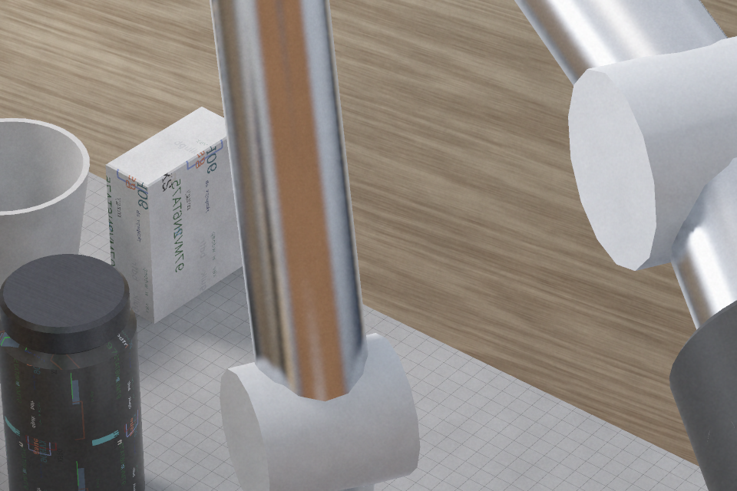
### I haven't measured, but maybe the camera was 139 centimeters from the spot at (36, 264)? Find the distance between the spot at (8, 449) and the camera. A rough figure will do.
~143 centimeters

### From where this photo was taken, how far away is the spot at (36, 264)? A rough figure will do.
~141 centimeters

